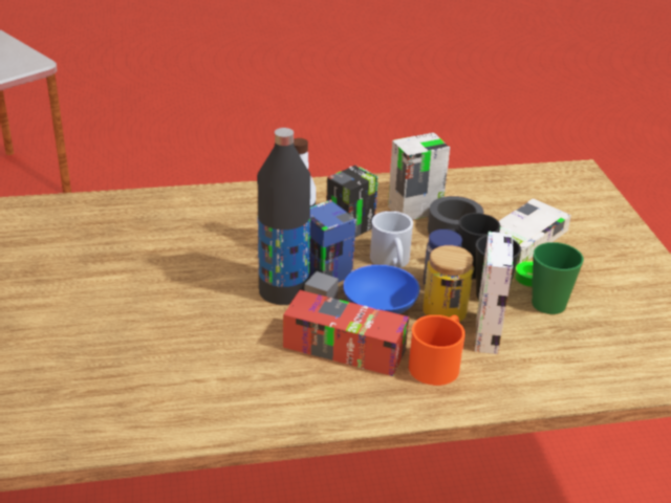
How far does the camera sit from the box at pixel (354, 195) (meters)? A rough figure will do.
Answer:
roughly 1.8 m
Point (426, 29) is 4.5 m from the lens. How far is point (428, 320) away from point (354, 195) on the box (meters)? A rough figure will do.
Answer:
roughly 0.3 m
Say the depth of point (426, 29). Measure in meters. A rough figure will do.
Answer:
4.5 m
